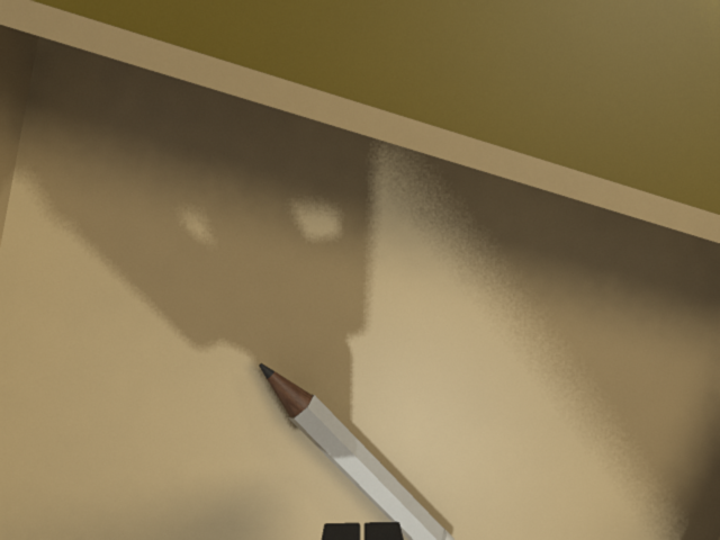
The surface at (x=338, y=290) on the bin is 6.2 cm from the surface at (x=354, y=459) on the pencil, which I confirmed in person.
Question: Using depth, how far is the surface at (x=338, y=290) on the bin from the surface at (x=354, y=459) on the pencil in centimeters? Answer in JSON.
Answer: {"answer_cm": 6.2}

